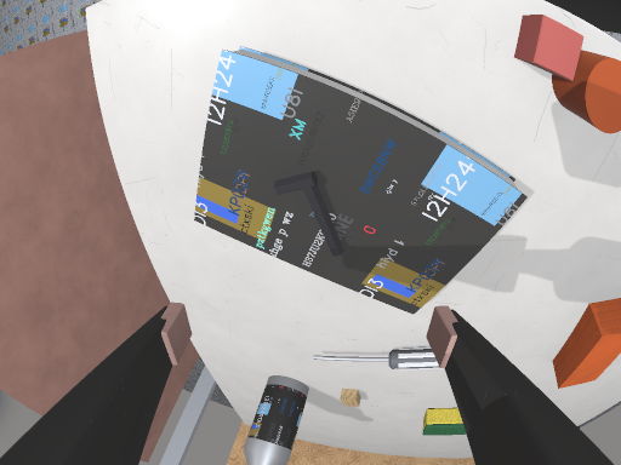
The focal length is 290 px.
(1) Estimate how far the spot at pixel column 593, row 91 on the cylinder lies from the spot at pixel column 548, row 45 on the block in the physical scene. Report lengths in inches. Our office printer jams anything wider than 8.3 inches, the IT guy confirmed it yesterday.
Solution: 1.1
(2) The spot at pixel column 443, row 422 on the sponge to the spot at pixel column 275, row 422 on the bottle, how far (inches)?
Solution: 9.7
